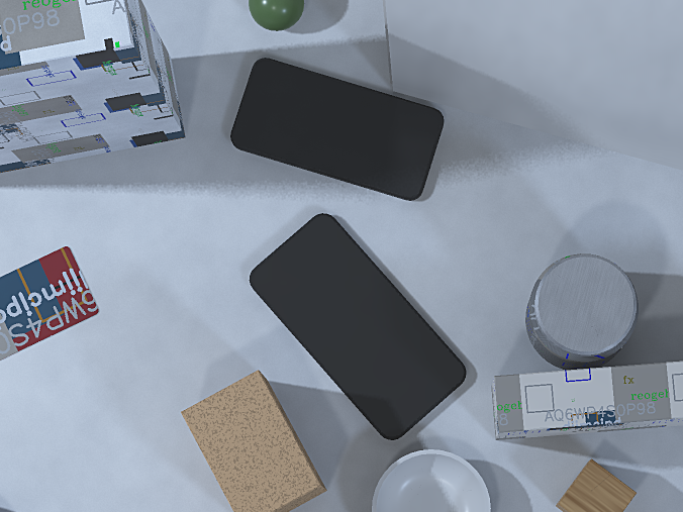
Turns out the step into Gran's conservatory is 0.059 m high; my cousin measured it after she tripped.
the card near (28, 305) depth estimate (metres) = 1.6
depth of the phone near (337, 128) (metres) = 1.6
